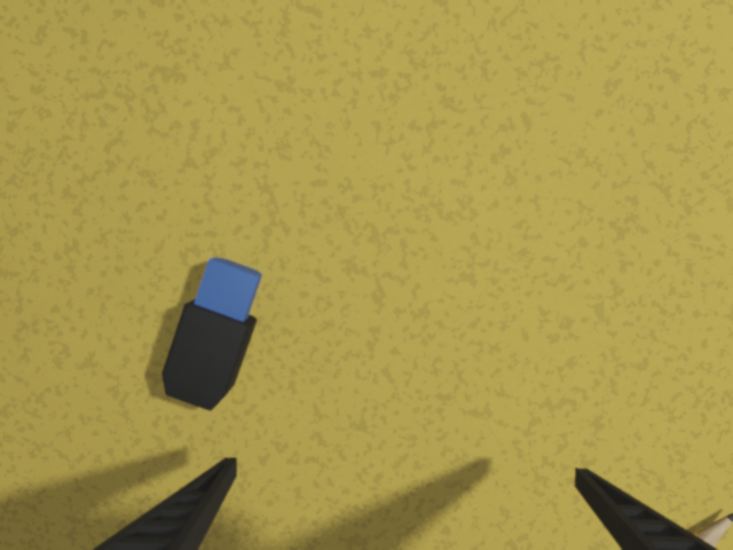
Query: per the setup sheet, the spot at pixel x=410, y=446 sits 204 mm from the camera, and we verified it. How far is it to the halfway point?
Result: That comes to 102 mm.
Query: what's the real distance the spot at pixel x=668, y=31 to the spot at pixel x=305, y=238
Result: It comes to 151 mm.
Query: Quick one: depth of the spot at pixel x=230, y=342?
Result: That's 183 mm.
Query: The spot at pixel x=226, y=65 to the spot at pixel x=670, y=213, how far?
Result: I get 173 mm.
